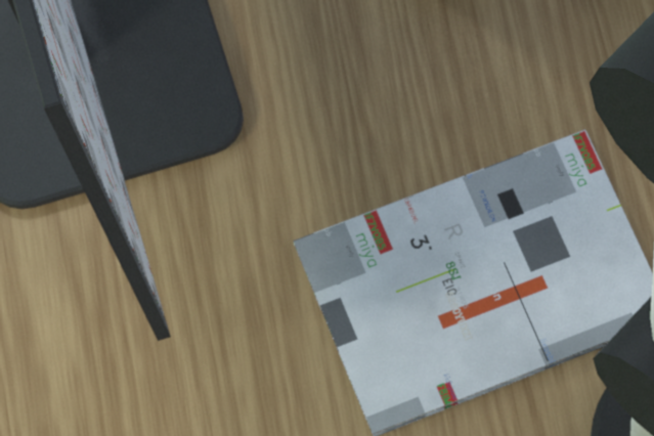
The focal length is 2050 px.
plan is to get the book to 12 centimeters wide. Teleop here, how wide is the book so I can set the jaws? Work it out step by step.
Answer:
Depth ≈ 128.6 cm
Edge pixels: (443, 183), (520, 379)
Apparent size = √((520 − 443)² + (379 − 183)²) = 211 px
Physical size = depth × apparent size / focal length = 128.6 × 211 / 2050 = 13.2 cm
